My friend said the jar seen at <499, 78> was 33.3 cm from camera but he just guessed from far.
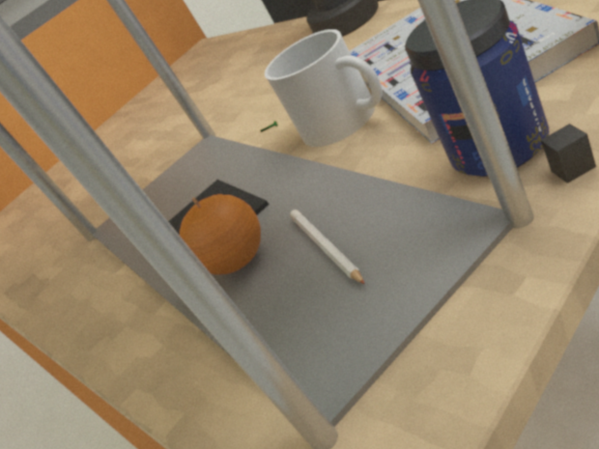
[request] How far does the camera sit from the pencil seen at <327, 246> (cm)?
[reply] Roughly 45.9 cm.
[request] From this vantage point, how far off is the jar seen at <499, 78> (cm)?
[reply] The depth is 39.7 cm.
